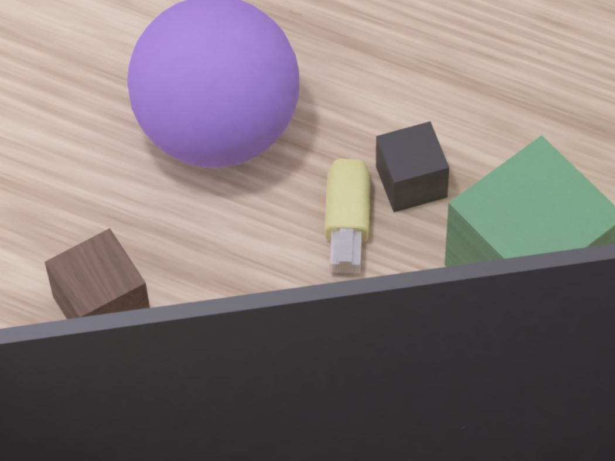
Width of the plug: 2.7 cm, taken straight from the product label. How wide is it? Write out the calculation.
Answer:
Real size = 2.7 cm (as stated)
There's nothing to calculate: the width is 2.7 cm.
